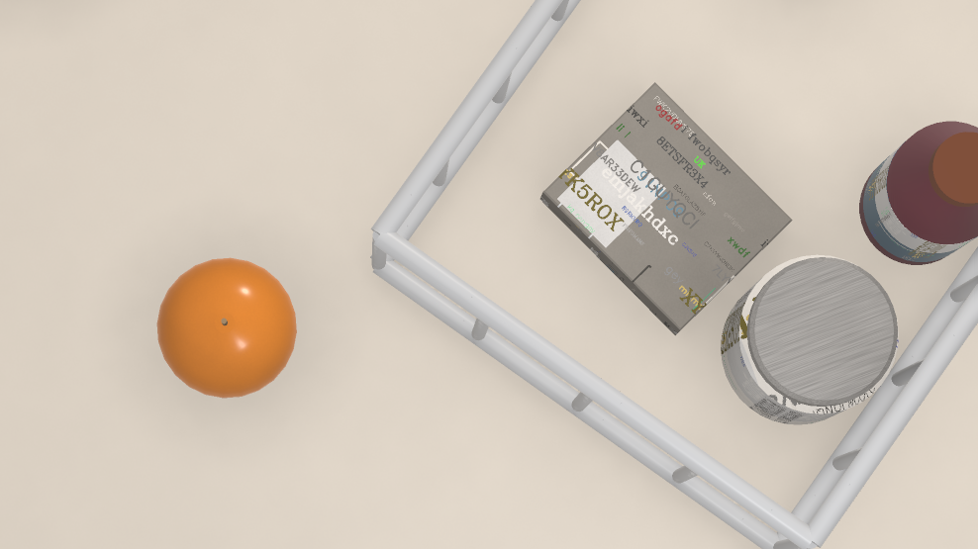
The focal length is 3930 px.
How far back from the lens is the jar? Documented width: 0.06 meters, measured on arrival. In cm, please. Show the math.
Real size ≈ 6.0 cm (as stated)
Edge pixels: (774, 269), (844, 409)
Size in pixels = √((844 - 774)² + (409 - 269)²) = 157 px
Depth = focal length · real size / size in pixels = 3930 · 6.0 / 157 = 150.2 cm
